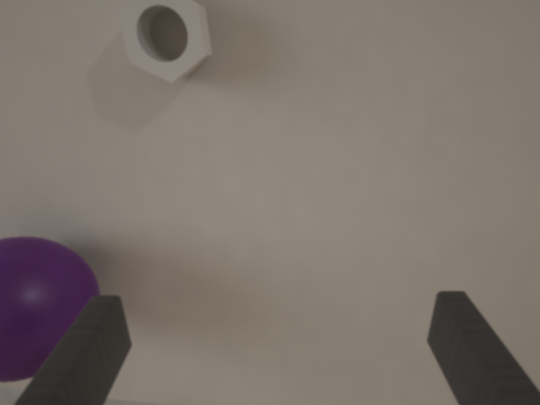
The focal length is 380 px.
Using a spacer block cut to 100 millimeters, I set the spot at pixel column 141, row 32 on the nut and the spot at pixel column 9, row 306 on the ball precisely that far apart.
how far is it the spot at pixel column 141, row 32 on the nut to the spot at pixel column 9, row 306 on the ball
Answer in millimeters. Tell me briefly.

It's 100 millimeters, as stated.

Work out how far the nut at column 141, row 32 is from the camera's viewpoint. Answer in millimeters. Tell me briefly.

Depth: 128 millimeters.

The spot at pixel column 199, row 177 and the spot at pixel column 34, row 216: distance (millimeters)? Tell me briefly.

75 millimeters

